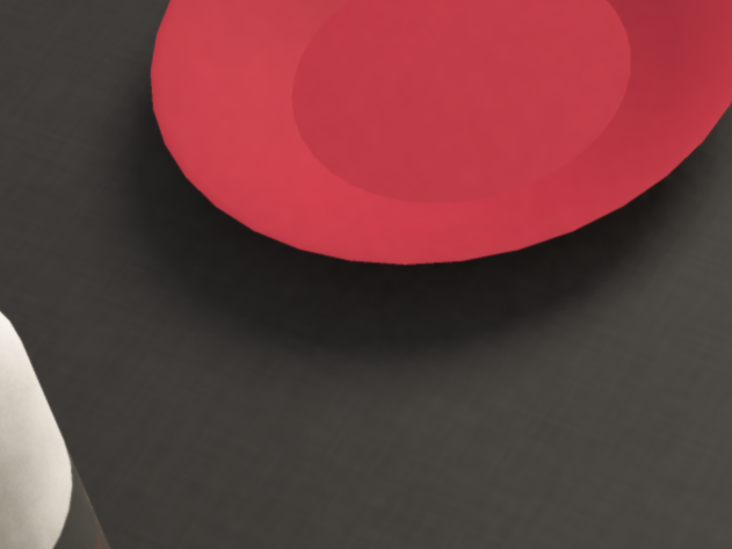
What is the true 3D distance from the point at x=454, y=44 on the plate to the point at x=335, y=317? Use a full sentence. The vector from the point at x=454, y=44 on the plate to the point at x=335, y=317 has a length of 11.1 cm.
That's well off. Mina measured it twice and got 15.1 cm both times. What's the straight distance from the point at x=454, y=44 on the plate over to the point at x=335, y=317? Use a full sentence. In the real scene, the point at x=454, y=44 on the plate and the point at x=335, y=317 are separated by 15.1 cm, point to point.
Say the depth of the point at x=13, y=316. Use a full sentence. The z-distance from the camera to the point at x=13, y=316 is 119 cm.
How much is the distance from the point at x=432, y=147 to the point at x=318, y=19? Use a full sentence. A string stretched from the point at x=432, y=147 to the point at x=318, y=19 would measure 9.9 cm.
